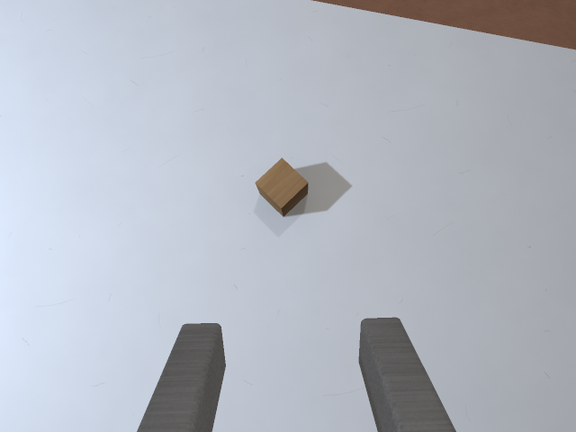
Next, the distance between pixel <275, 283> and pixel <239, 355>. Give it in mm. The distance is about 77 mm.
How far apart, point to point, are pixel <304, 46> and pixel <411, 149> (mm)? Estimated: 179 mm.
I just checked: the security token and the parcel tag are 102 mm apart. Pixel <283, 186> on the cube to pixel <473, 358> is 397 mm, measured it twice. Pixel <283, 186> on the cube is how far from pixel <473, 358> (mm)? It comes to 397 mm.
